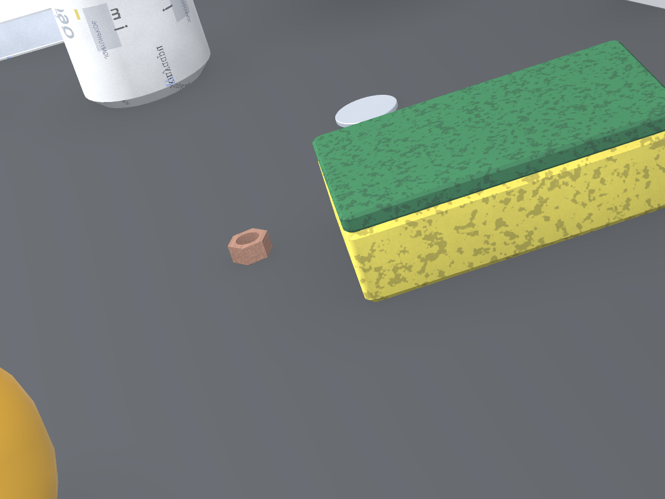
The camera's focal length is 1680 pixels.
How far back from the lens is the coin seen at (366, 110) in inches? About 26.2 inches
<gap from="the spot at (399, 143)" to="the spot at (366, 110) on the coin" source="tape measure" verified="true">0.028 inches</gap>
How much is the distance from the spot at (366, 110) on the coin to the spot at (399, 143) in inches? I think there's been a mix-up: it looks like 4.6 inches, not 0.028 inches.
